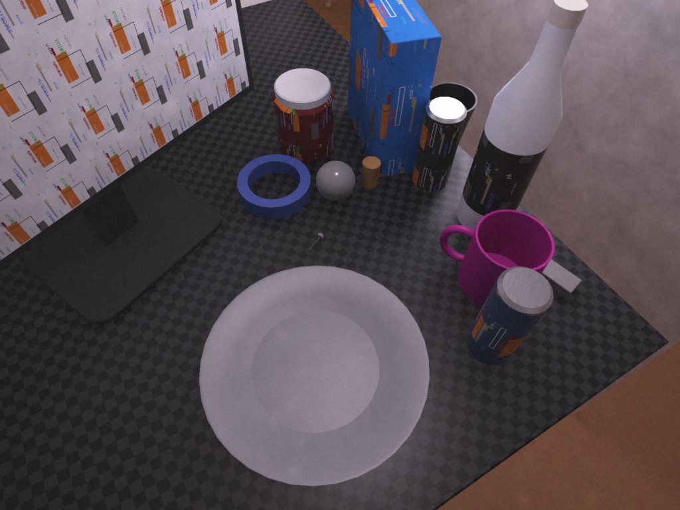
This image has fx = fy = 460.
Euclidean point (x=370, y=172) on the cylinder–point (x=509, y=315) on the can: 31 cm
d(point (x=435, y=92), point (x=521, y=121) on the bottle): 23 cm
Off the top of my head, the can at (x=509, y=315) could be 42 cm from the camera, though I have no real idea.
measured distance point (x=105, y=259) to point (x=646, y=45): 86 cm
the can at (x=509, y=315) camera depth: 44 cm
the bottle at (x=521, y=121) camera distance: 49 cm
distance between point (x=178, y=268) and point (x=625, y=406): 130 cm
